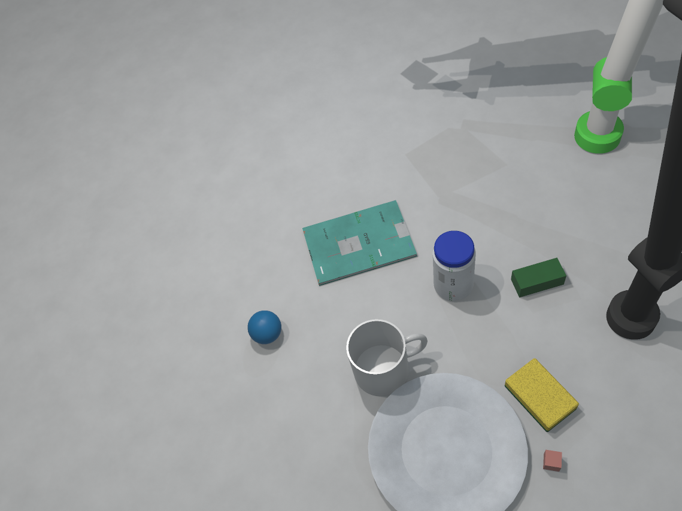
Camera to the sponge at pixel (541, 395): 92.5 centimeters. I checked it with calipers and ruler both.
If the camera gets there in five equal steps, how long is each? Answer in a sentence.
It works out to 18.5 centimeters.

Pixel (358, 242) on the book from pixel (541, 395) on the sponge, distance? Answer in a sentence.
As the crow flies, pixel (358, 242) on the book to pixel (541, 395) on the sponge is 36.6 centimeters.

